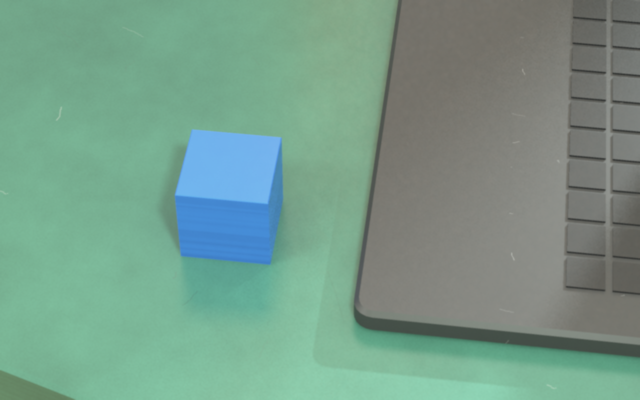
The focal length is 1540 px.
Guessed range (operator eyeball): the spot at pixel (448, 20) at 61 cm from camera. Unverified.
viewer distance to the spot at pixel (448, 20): 74.5 cm.
